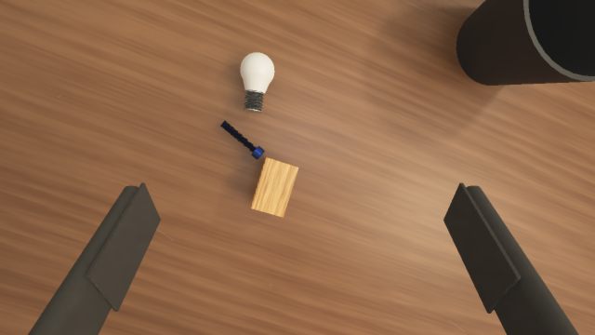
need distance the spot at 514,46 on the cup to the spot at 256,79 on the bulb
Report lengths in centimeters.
about 16.3 centimetres
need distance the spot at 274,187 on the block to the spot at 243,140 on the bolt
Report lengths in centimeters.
about 4.5 centimetres
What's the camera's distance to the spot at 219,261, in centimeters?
about 23.5 centimetres
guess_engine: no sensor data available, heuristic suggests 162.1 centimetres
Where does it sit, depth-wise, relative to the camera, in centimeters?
about 23.5 centimetres
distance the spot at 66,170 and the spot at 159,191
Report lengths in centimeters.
about 6.5 centimetres
